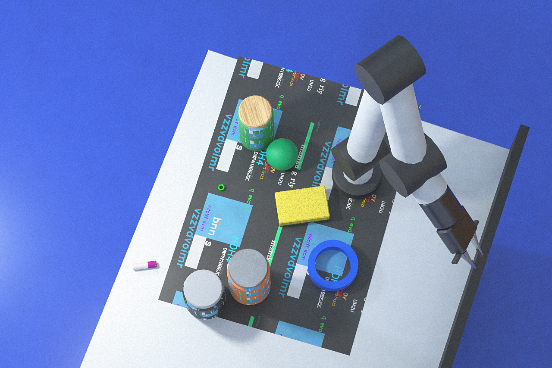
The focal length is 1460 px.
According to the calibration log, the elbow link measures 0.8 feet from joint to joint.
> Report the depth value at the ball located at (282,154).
Roughly 10.1 feet
